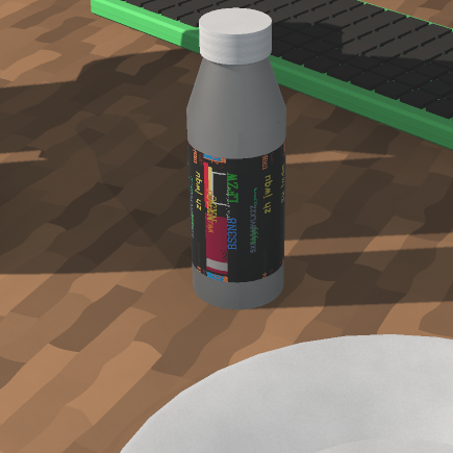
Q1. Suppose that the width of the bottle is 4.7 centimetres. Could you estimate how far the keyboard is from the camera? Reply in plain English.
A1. Depth: 80.5 centimetres.

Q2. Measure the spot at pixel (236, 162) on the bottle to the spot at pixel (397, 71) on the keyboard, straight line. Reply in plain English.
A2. 29.4 centimetres

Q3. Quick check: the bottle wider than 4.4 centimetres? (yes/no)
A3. yes

